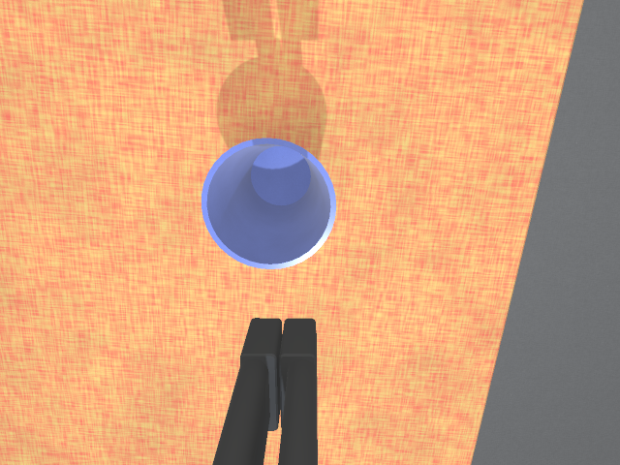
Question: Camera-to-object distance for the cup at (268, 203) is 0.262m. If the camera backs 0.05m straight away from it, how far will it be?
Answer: That would be 0.312m.

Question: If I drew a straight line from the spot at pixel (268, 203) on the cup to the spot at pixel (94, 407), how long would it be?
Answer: It comes to 0.208m.

